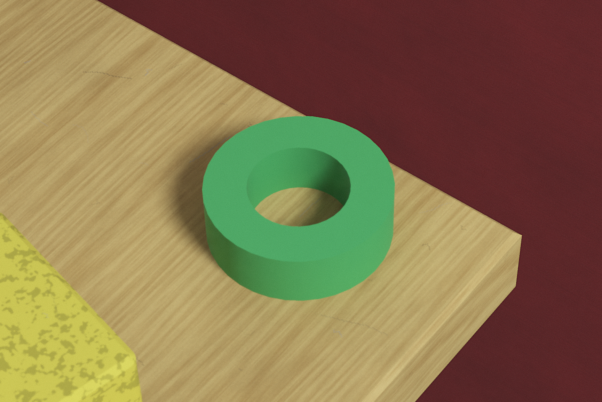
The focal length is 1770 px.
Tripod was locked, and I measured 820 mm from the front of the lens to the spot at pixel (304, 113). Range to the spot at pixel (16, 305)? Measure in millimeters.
359

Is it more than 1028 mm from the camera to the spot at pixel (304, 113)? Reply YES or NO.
NO

